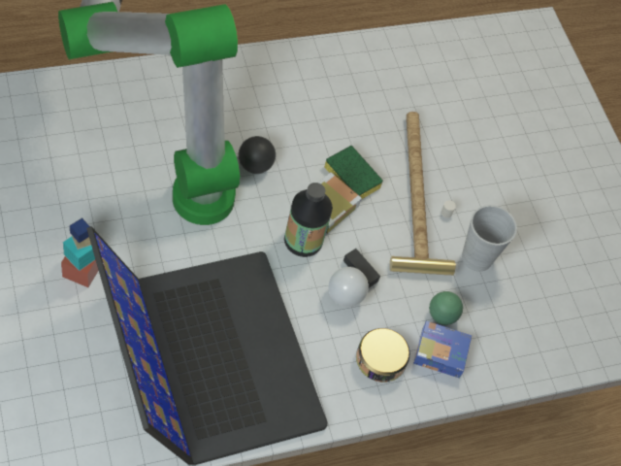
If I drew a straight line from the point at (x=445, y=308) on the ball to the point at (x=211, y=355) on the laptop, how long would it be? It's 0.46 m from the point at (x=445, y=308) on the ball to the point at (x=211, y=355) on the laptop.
It's 0.46 m, as stated.
